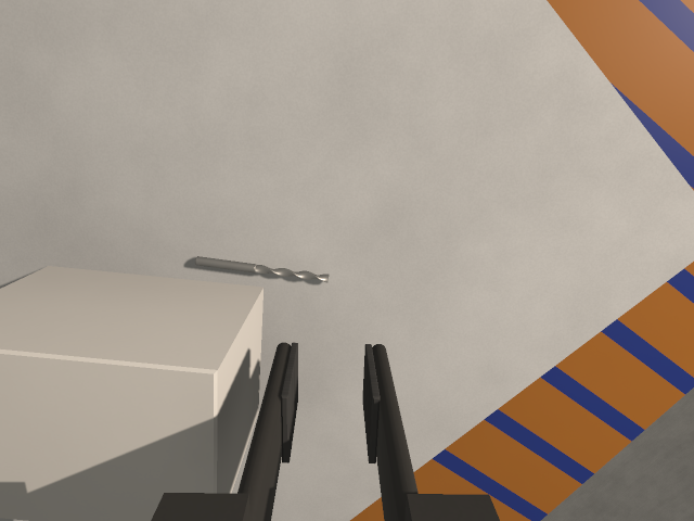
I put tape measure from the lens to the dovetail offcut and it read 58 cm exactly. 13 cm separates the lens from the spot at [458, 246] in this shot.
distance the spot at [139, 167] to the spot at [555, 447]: 16.7 cm.
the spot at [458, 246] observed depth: 13 cm.
